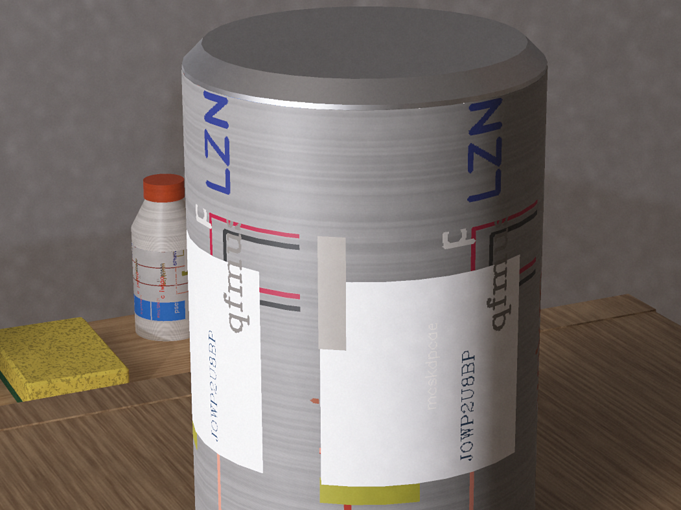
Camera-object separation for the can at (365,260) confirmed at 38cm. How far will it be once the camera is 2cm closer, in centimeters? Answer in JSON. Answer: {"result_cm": 36}
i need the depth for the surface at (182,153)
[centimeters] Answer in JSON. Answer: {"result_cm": 277.2}
